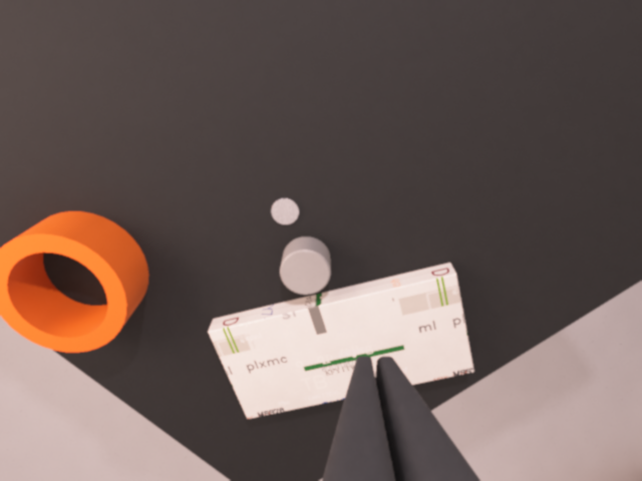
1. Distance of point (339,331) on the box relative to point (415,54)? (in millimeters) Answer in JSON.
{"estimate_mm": 228}
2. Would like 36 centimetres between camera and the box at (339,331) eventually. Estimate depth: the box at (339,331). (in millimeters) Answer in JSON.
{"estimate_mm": 394}
